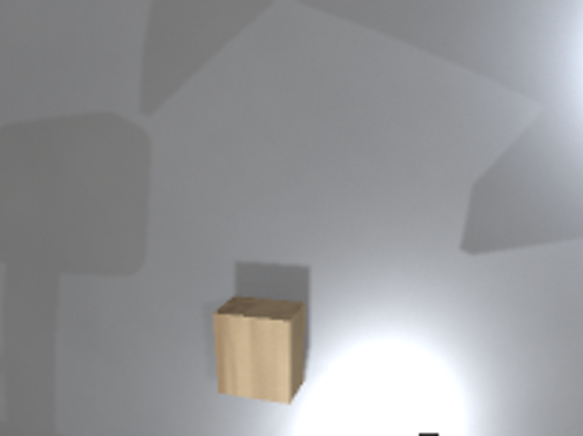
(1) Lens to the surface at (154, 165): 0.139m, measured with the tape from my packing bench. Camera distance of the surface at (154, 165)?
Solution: 0.139m.
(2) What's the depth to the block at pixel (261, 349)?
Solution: Approx. 0.125m.
